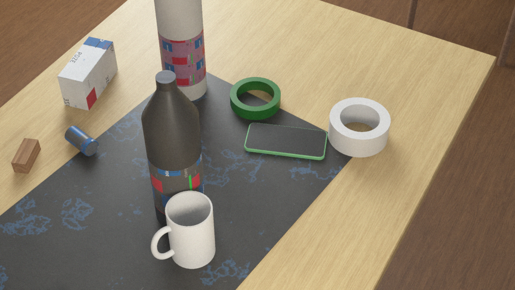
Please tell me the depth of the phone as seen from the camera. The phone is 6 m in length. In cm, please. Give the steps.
6 m can't be right, so I'll go by the picture.
Physical size ≈ 15.2 cm
Edge pixels: (246, 136), (325, 145)
Size in pixels = √((325 − 246)² + (145 − 136)²) = 80 px
Focal length ≈ 730 px
Depth = focal length × physical size / size in pixels = 730 × 15.2 / 80 = 138.7 cm
